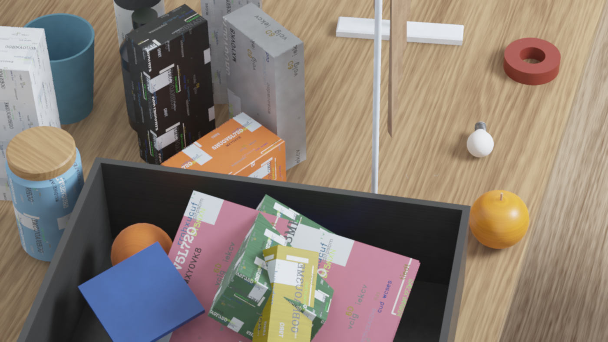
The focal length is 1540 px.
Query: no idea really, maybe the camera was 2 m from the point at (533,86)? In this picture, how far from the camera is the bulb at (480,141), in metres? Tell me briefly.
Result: It's roughly 1.78 m from the lens.
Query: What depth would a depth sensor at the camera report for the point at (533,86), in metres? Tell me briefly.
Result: That's 1.89 m.
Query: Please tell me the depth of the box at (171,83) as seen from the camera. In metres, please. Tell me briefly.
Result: It's 1.71 m away.
